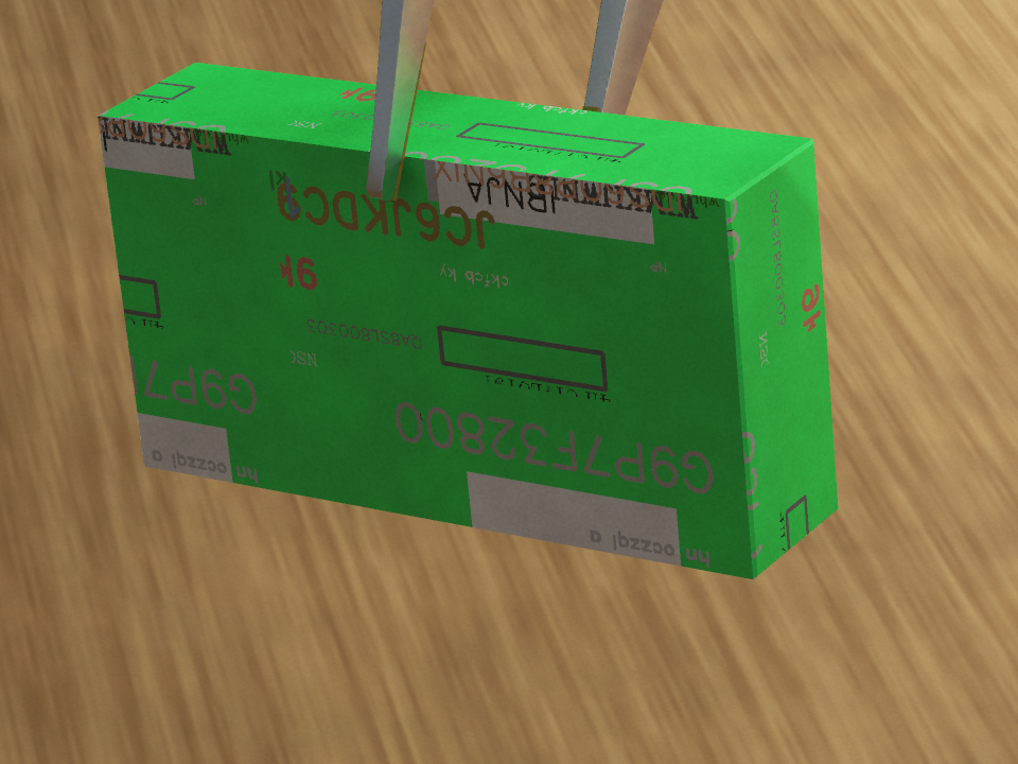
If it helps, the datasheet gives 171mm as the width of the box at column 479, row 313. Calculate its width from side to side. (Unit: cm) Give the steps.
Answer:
Actual span ≈ 17.1 cm (given)
There's nothing to calculate: the width is 17.1 cm.
